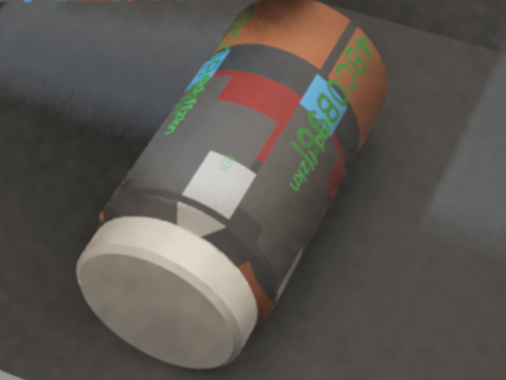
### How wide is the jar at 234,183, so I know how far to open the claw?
2.3 inches

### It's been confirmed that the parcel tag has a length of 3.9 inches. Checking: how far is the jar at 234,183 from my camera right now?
13.1 inches

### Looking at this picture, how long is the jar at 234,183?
5.1 inches

